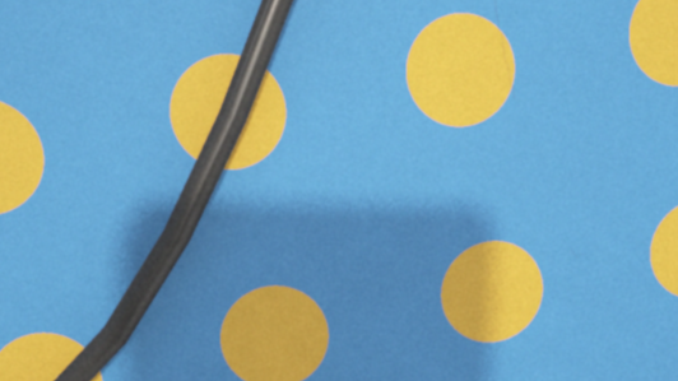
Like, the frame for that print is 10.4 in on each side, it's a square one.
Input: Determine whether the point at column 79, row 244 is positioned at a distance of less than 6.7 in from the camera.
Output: Yes
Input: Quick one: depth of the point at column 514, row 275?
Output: Close to 5 in.
